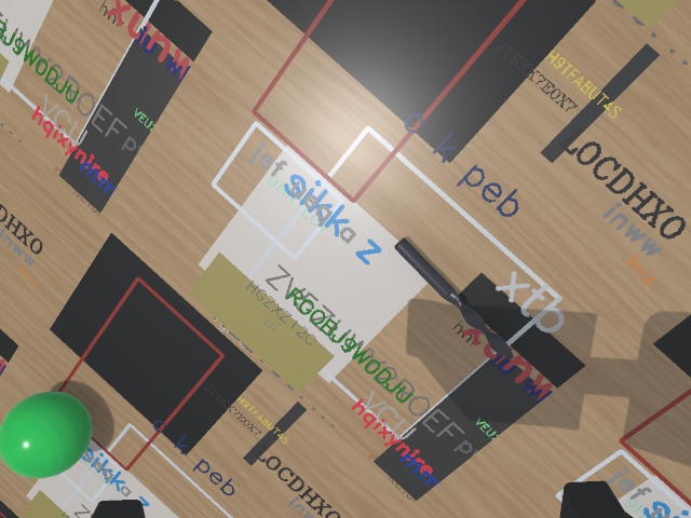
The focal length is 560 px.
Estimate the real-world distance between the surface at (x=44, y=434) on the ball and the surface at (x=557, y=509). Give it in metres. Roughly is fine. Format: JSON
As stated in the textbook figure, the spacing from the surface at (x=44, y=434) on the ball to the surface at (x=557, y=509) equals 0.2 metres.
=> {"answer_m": 0.2}
